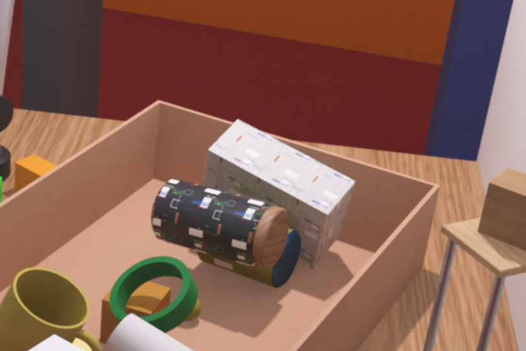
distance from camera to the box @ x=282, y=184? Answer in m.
1.43 m
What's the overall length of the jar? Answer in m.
0.16 m
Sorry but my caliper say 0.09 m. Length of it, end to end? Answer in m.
0.09 m
